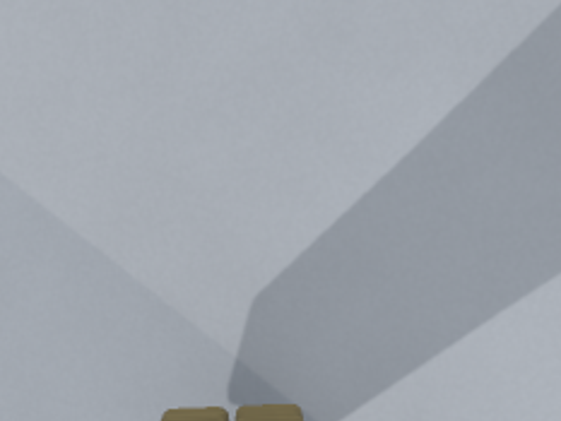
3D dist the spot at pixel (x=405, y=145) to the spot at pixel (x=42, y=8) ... 5.2 centimetres
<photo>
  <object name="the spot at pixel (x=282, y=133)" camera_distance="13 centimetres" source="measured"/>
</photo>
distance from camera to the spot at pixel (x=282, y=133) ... 13 centimetres
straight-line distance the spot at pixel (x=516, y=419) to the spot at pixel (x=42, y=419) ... 5.9 centimetres
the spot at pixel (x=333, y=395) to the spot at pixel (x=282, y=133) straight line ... 3.2 centimetres
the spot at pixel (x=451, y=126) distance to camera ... 12.6 centimetres
